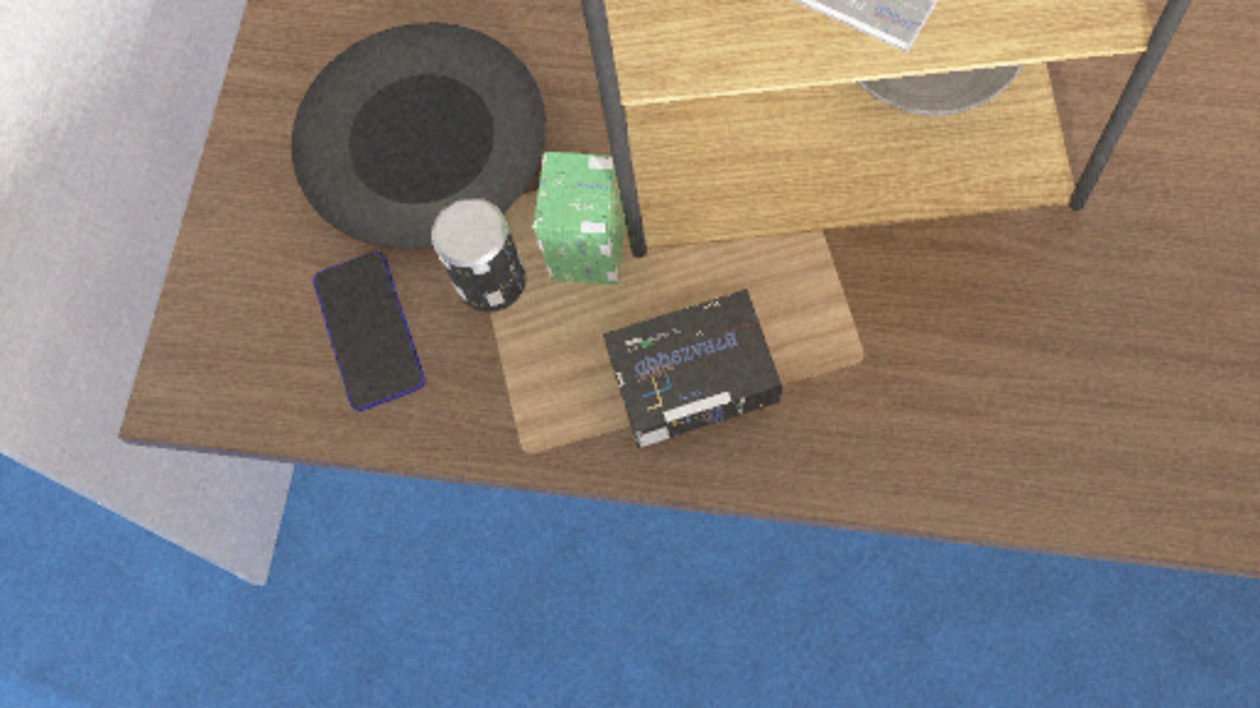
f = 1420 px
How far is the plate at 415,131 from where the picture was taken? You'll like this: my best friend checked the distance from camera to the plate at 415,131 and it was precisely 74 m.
74 m can't be right. It looks like about 1.41 m.
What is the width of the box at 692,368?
Something like 0.13 m.
